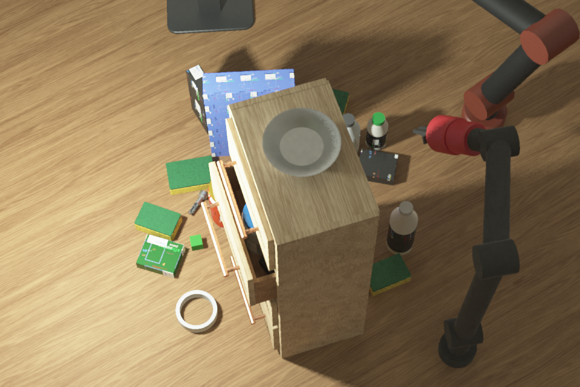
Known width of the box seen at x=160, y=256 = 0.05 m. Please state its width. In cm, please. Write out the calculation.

True span = 5.0 cm (your figure)
Answer: 5.0 cm
